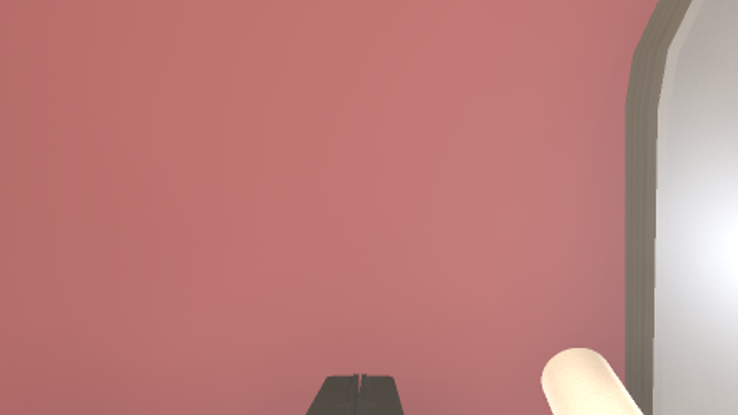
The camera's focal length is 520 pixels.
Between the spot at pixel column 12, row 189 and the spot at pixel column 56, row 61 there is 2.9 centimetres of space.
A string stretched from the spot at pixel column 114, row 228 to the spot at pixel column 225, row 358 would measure 3.7 centimetres.
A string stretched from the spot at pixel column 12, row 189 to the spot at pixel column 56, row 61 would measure 2.9 centimetres.
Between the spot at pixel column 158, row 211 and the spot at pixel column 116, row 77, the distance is 2.7 centimetres.
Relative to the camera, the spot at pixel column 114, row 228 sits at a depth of 11.4 centimetres.
